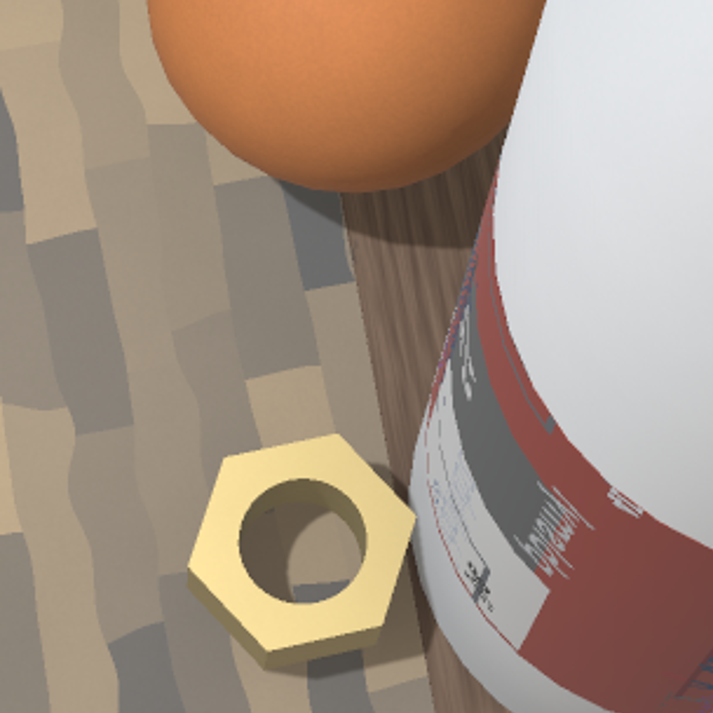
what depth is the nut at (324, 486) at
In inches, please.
roughly 22.8 in

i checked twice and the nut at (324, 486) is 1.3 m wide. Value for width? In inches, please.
Roughly 1.3 in. The 1.3 m figure must have the wrong number or unit.

